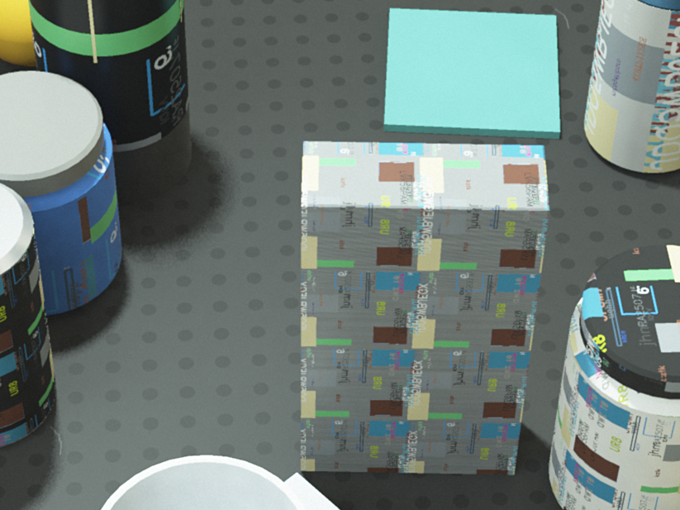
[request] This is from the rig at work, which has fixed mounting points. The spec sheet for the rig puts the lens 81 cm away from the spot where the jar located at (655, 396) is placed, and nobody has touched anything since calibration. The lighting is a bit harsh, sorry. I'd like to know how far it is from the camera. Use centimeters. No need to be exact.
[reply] 81 cm
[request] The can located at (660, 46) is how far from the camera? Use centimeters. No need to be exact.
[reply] approx. 97 cm
